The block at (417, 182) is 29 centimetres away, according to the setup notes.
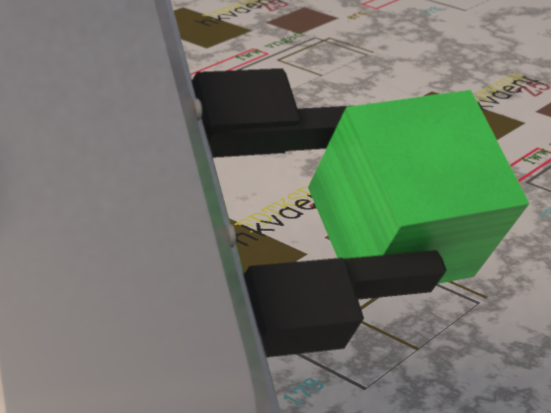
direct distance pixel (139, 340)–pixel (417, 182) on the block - 8.2 centimetres
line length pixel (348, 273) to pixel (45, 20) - 9.1 centimetres
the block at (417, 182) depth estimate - 29 centimetres
